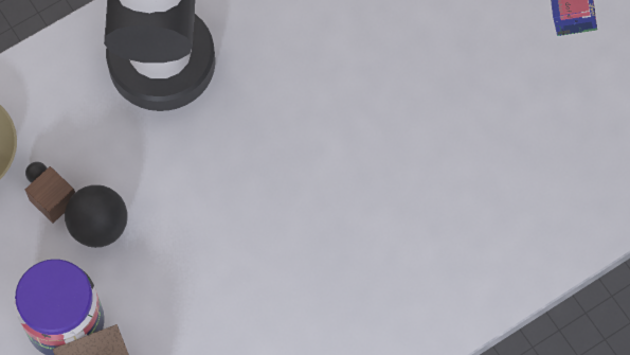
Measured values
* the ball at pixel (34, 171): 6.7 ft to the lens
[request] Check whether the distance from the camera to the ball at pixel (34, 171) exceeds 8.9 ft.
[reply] no
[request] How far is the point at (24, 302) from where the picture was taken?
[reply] 6.2 ft
